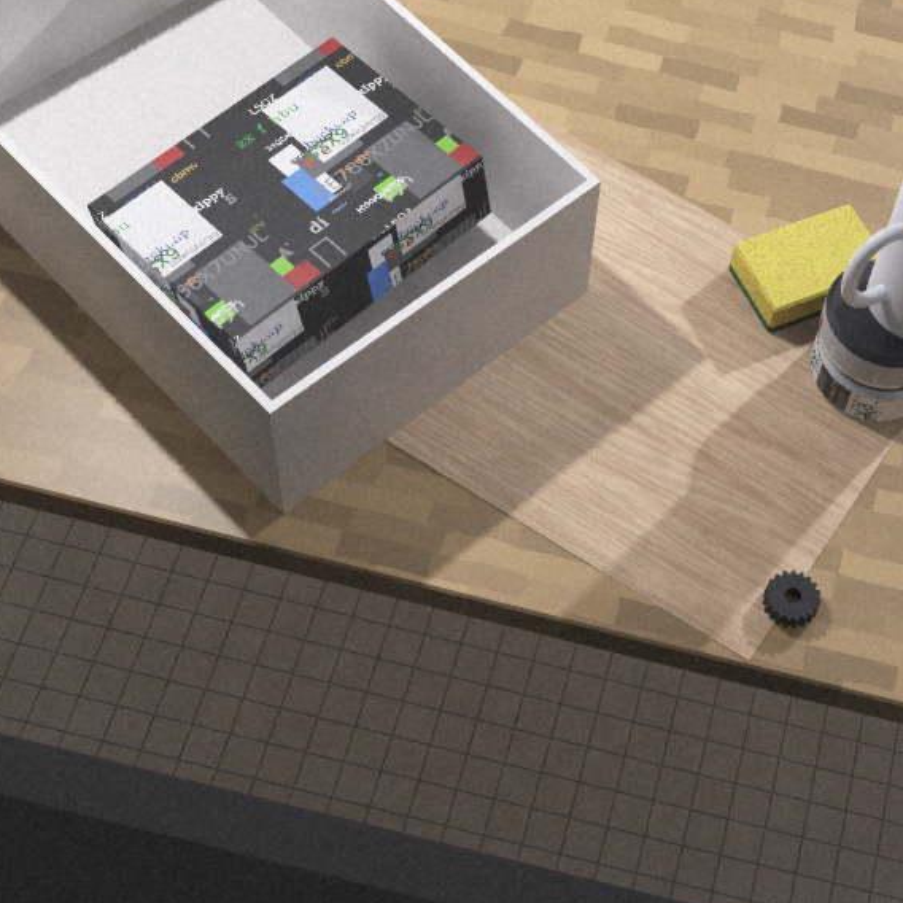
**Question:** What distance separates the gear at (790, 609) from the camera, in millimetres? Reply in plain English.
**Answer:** The distance from the camera to the gear at (790, 609) is 1150 mm.

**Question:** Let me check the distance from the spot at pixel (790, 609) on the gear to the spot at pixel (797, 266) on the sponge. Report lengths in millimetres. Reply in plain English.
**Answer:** A straight line from the spot at pixel (790, 609) on the gear to the spot at pixel (797, 266) on the sponge would be 252 mm long.

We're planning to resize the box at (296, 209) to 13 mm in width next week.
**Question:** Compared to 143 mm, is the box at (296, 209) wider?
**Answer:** Yes.

